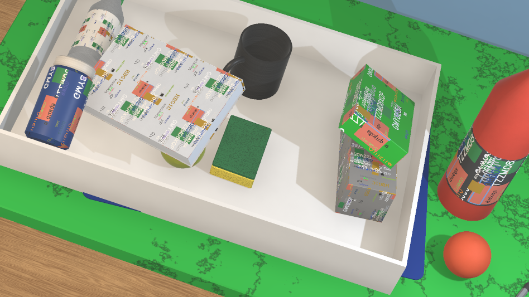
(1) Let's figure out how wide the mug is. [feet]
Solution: 0.3 feet
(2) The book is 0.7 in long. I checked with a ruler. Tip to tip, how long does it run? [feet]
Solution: About 0.7 feet, going by the photo. Is 0.7 in a typo?
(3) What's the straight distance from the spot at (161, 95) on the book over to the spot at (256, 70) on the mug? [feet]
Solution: 0.6 feet
